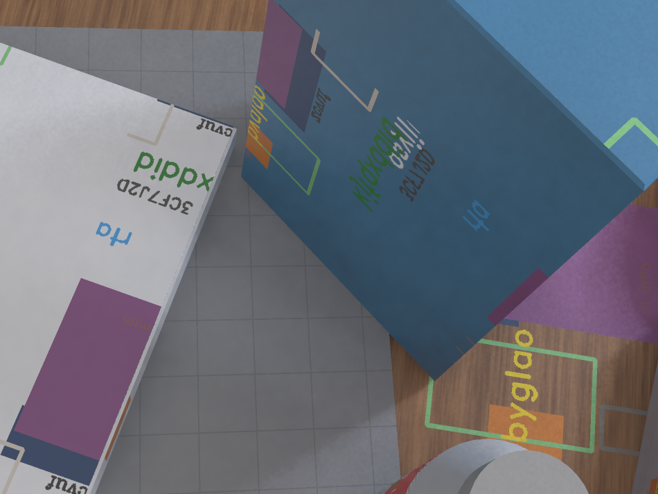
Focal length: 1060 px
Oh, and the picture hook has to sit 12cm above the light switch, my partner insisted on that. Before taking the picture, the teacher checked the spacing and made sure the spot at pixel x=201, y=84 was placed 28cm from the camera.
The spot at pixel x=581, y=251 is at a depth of 28cm.
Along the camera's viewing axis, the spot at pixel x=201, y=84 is 28cm out.
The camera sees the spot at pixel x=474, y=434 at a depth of 26cm.
